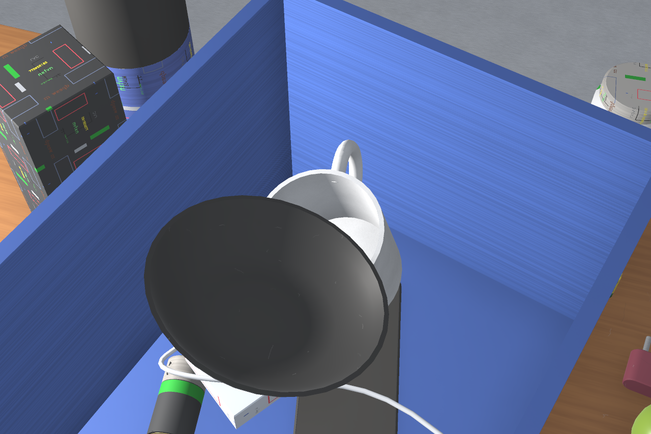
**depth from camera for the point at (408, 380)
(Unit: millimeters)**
671

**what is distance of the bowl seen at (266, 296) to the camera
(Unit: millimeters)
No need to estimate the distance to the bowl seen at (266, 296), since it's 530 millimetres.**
530

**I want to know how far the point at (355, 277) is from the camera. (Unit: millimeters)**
538

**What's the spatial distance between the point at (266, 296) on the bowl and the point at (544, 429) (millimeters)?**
259

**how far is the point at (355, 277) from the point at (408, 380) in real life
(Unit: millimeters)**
166

